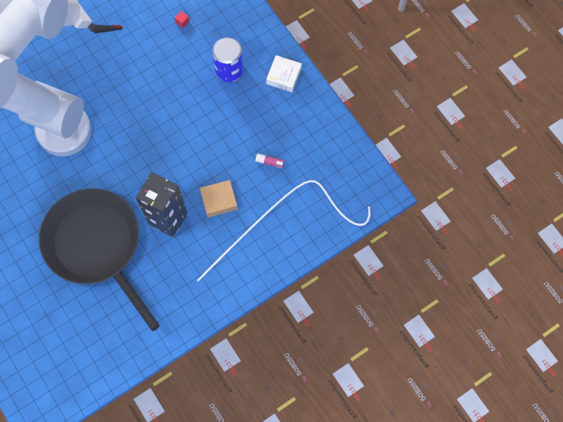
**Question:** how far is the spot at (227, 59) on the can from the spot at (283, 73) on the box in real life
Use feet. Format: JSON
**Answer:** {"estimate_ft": 0.5}

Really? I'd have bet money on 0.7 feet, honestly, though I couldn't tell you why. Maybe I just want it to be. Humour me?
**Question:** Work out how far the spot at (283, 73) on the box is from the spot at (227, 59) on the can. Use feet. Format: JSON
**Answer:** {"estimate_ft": 0.5}

